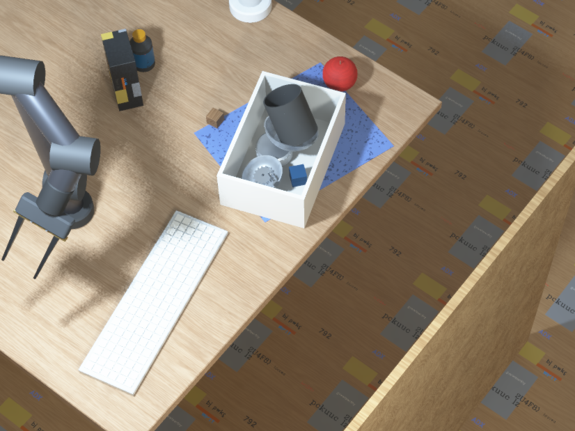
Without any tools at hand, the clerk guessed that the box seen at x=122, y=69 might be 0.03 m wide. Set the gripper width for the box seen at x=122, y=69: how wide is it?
Approximately 0.06 m.
